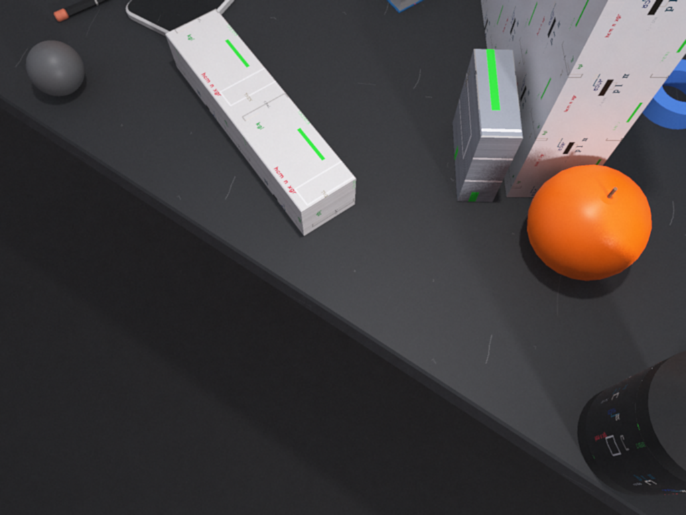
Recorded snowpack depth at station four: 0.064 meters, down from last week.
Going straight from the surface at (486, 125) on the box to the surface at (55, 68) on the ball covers 0.331 meters.
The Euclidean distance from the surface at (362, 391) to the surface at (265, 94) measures 0.688 meters.
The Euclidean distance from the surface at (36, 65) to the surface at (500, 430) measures 0.439 meters.
